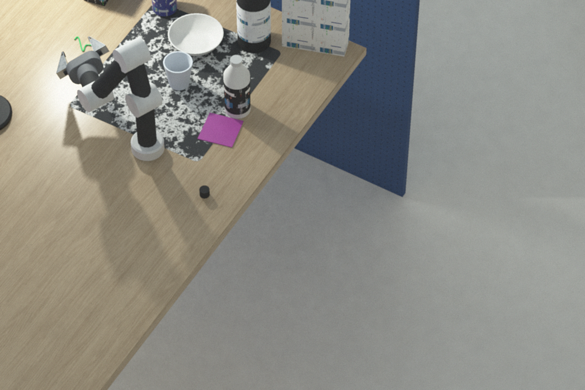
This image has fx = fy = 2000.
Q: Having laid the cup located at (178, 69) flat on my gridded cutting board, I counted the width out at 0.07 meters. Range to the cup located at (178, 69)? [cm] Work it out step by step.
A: True size = 7.0 cm (as stated)
Edge pixels: (165, 70), (191, 70)
Size in pixels = 191 - 165 = 26 px
Distance from the camera = focal length * true size / size in pixels = 2000 * 7.0 / 26 = 538.5 cm
